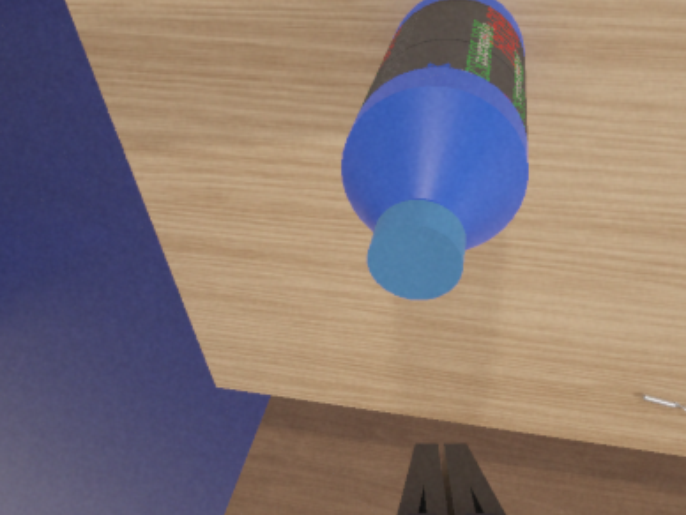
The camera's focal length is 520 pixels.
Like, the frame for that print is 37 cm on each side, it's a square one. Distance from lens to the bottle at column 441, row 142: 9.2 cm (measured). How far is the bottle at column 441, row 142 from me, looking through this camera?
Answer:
According to the information above, 9.2 cm.
